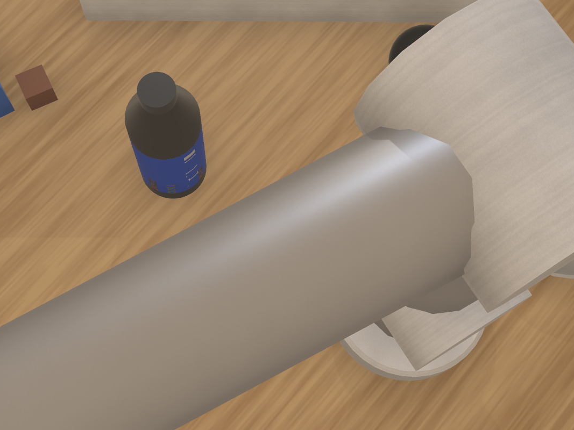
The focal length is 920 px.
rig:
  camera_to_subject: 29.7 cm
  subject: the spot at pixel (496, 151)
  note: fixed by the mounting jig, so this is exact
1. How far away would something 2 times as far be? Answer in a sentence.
That would be 59.4 cm.
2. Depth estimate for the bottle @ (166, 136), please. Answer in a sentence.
The depth is 54.9 cm.
